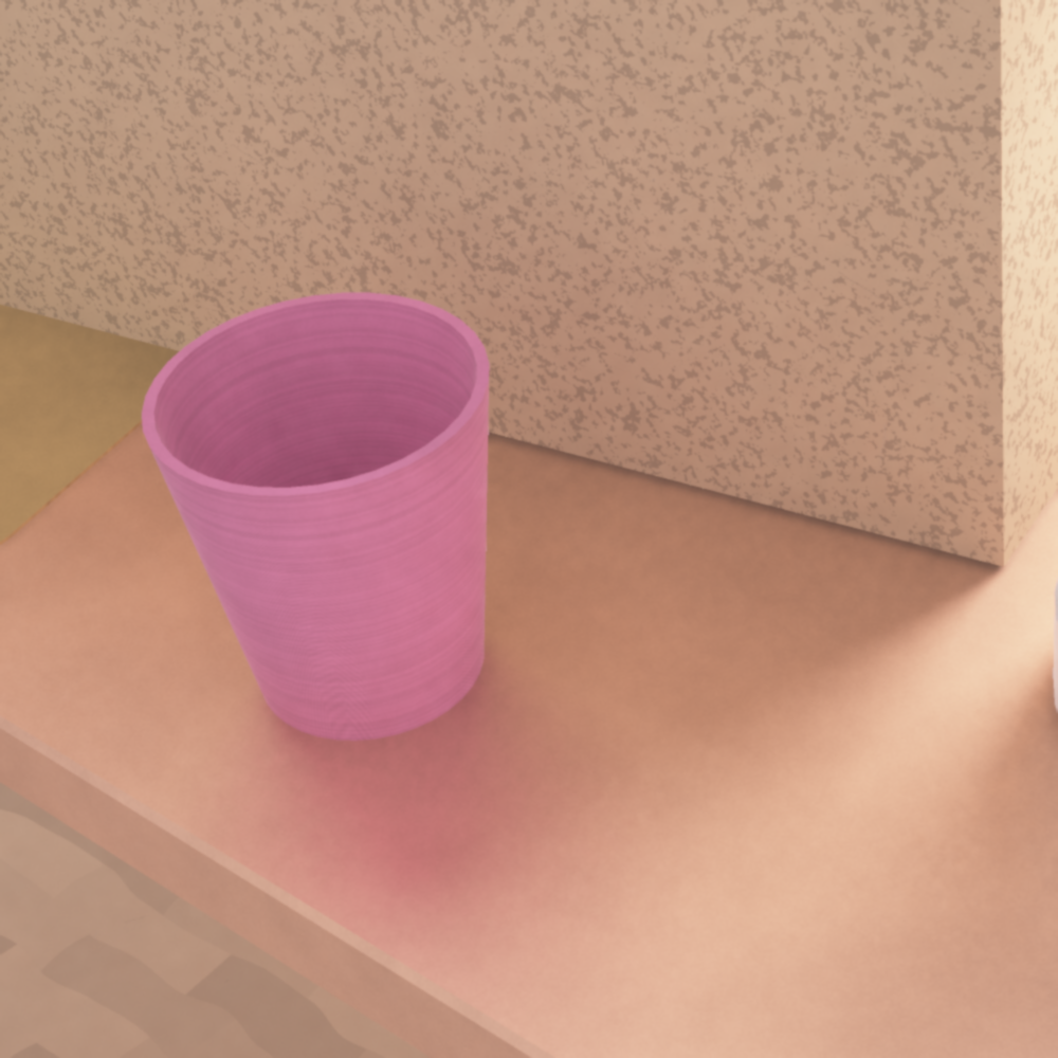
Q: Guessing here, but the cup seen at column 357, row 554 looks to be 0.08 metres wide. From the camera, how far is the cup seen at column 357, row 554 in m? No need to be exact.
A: 0.59 metres, roughly.
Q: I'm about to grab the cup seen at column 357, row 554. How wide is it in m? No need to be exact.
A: Just about 0.07 metres.
